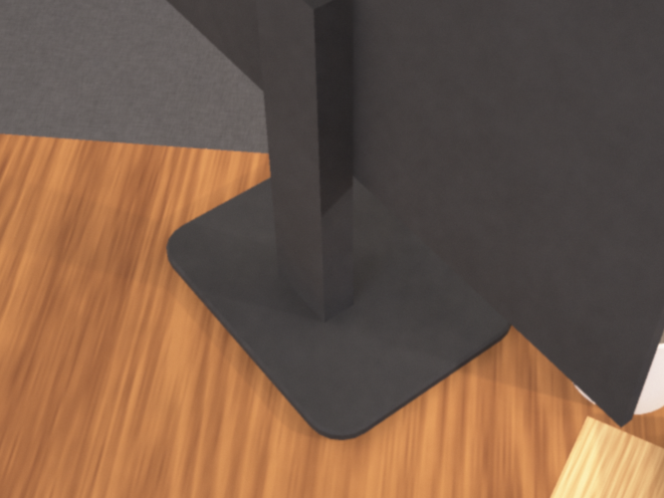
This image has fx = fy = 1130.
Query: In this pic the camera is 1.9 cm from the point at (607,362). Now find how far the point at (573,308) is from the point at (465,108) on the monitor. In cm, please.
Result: 11.3 cm.
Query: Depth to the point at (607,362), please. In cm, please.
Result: About 56 cm, going by the photo. Is 1.9 cm a typo?
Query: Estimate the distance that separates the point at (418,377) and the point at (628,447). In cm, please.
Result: 14.3 cm.
